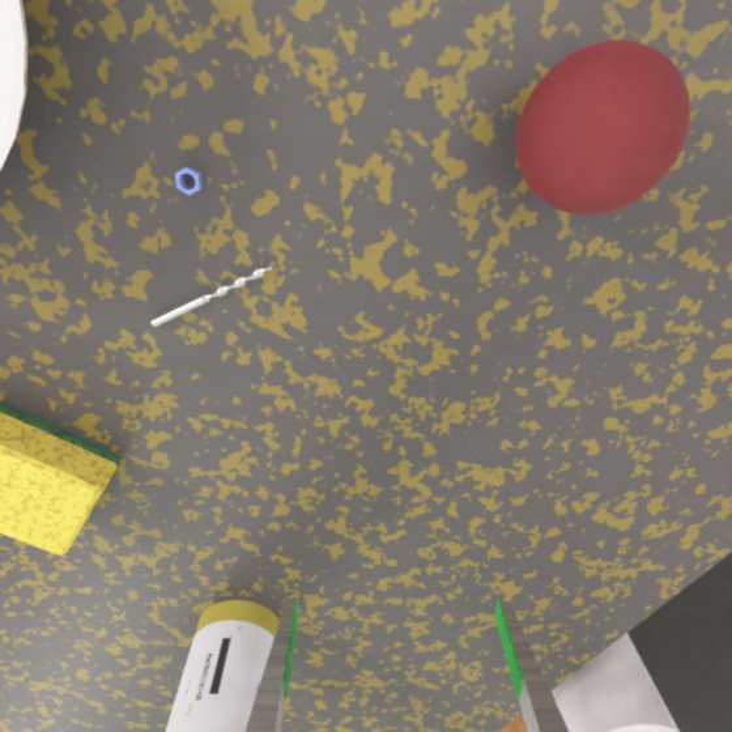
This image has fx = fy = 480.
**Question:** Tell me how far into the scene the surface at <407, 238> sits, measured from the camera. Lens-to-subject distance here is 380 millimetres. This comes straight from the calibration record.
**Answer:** 380 millimetres.

